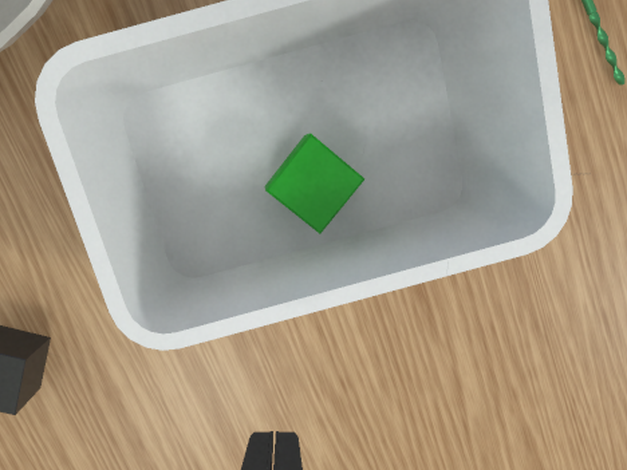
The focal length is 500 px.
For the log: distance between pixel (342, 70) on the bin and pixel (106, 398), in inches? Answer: 7.1
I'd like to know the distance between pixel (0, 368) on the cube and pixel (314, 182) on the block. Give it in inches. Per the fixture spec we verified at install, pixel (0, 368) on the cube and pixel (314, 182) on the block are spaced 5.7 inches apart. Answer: 5.7
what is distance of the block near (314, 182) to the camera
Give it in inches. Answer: 7.5
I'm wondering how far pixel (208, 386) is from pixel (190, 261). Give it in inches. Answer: 2.4
